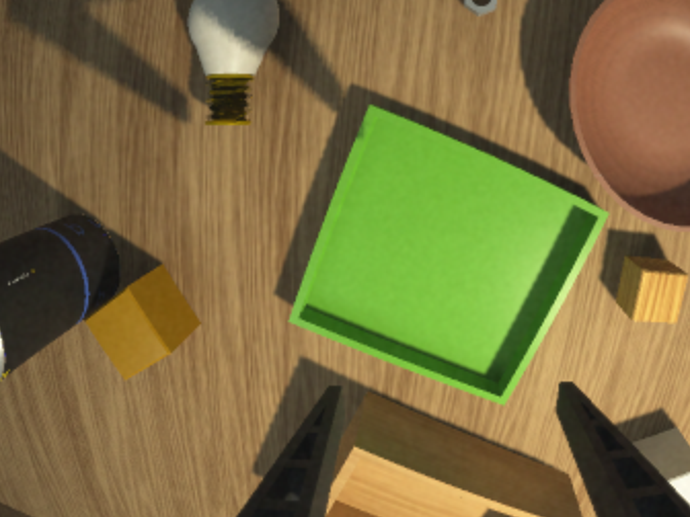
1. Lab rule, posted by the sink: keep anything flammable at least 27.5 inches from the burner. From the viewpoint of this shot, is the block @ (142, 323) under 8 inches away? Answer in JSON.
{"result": false}
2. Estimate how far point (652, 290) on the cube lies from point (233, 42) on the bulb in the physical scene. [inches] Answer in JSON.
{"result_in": 9.8}
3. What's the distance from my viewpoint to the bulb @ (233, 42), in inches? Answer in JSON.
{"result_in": 8.7}
